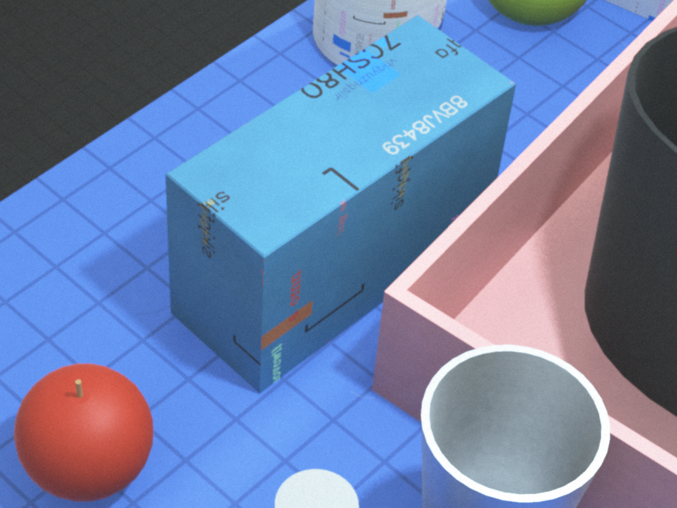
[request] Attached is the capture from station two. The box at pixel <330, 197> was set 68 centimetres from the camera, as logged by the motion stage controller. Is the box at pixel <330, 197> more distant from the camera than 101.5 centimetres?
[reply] no
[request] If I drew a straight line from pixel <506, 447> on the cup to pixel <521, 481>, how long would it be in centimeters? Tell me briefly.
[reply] It comes to 2 centimetres.
